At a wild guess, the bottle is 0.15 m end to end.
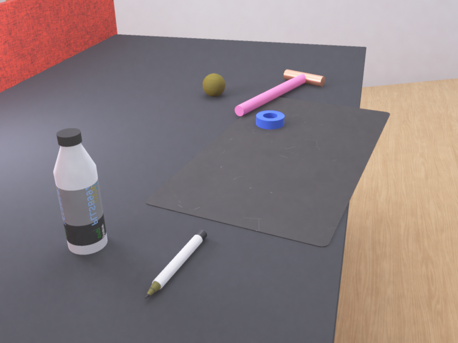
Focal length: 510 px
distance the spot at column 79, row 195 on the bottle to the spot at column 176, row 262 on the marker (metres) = 0.15
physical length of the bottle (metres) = 0.18
